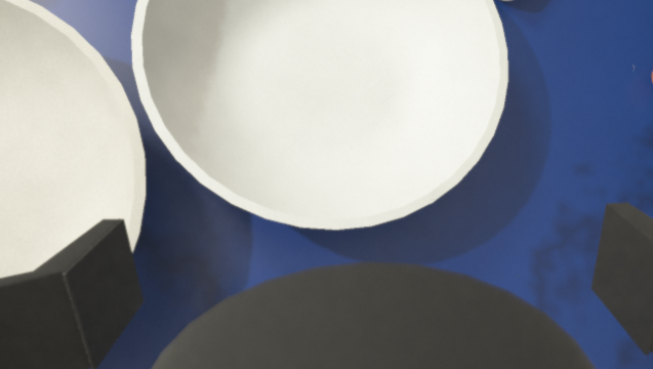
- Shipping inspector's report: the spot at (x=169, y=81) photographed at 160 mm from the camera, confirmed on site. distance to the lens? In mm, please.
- Measured from the camera, the spot at (x=169, y=81) is 160 mm away.
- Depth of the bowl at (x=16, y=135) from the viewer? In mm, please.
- The bowl at (x=16, y=135) sits 168 mm from the camera.
